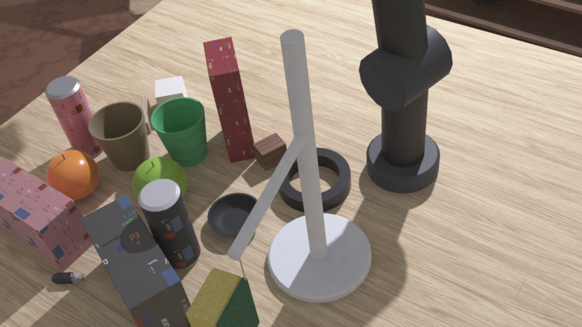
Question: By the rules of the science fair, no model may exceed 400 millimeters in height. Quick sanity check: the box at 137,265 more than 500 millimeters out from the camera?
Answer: Yes

